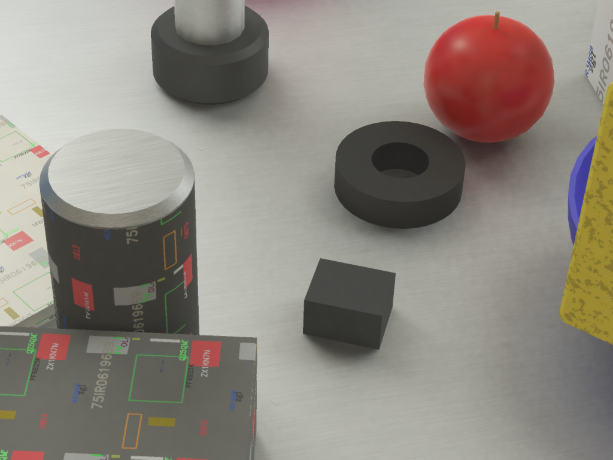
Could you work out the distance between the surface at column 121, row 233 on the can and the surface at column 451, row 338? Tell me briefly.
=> Around 7.8 inches.
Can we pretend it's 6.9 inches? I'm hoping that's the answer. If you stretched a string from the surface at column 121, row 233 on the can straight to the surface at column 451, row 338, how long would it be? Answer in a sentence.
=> I'd say 7.8 inches.
